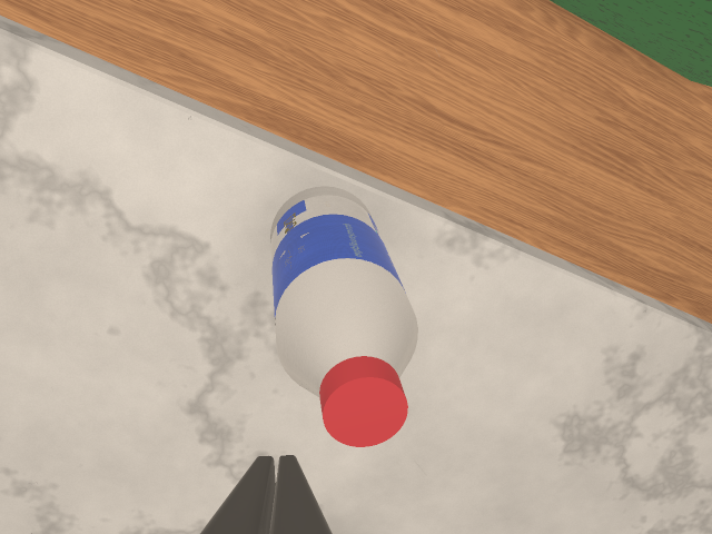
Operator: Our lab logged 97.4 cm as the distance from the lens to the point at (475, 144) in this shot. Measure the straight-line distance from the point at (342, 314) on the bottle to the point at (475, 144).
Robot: 78.6 cm
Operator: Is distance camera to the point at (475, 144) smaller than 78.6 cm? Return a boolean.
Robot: False
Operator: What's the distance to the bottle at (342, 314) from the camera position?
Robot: 23.6 cm
